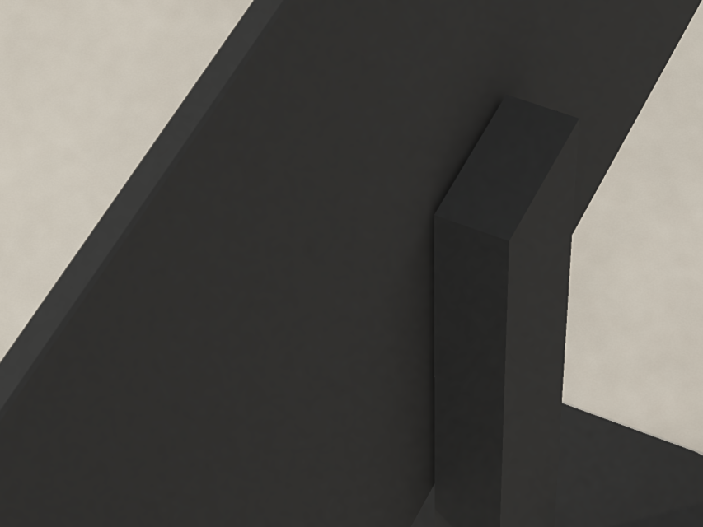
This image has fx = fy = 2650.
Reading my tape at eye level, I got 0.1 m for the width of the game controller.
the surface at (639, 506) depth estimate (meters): 1.062
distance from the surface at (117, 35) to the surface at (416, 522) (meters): 0.315
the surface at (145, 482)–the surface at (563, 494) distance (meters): 0.436
